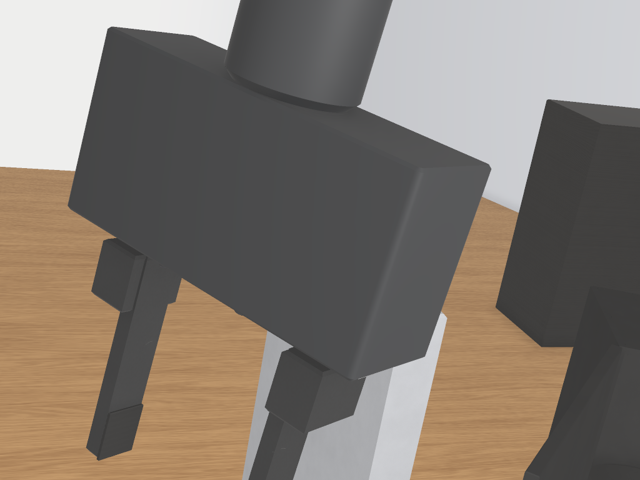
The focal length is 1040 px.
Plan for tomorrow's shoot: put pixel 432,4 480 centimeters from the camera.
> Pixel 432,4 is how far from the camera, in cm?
About 516.1 centimeters from the camera.
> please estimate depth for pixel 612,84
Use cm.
That's 445.1 centimeters.
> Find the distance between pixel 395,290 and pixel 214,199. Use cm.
Somewhere around 6.5 centimeters.
